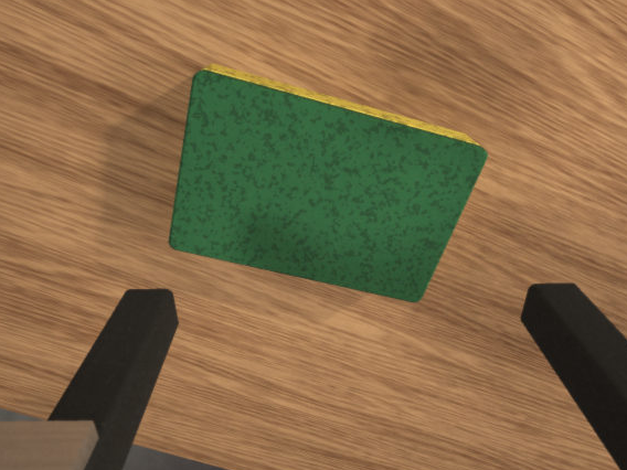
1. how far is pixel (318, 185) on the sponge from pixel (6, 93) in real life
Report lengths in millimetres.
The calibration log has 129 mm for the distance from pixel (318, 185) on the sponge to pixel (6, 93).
129 mm
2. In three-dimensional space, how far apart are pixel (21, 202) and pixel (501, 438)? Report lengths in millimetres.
290 mm
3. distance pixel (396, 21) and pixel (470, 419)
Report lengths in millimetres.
221 mm
